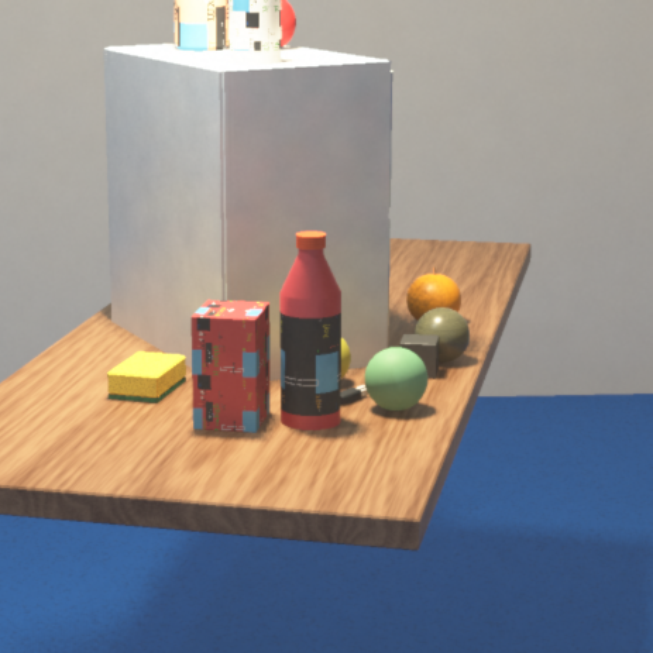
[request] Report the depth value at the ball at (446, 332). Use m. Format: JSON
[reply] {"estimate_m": 1.9}
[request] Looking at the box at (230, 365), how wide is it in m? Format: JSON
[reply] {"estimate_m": 0.08}
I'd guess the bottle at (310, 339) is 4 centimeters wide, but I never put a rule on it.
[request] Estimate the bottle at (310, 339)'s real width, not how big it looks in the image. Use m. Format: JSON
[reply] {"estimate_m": 0.06}
